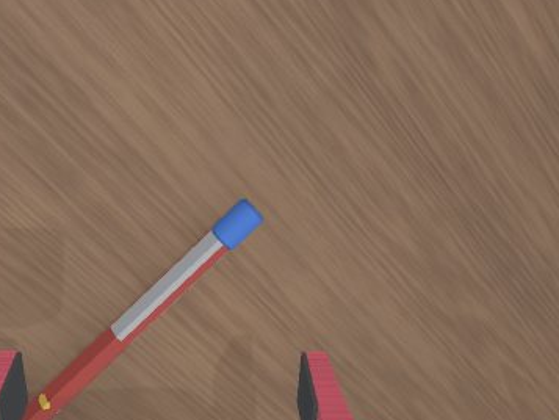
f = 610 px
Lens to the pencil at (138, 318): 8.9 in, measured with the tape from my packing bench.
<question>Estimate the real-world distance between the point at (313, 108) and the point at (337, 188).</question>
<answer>~1.4 in</answer>
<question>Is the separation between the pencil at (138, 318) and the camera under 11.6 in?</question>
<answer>yes</answer>
